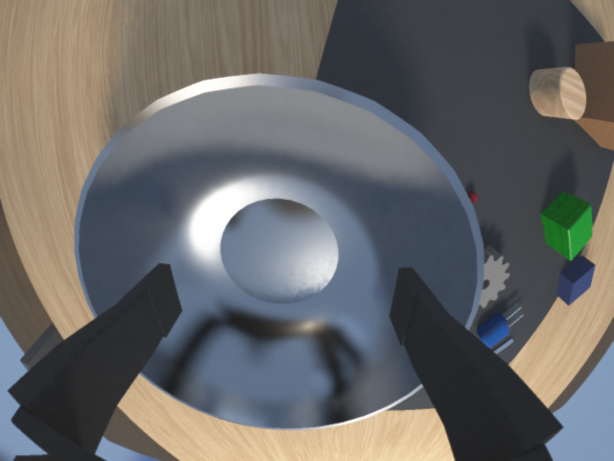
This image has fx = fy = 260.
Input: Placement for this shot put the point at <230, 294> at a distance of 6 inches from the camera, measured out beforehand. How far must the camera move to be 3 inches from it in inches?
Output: 3
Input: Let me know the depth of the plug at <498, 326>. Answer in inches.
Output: 6.1
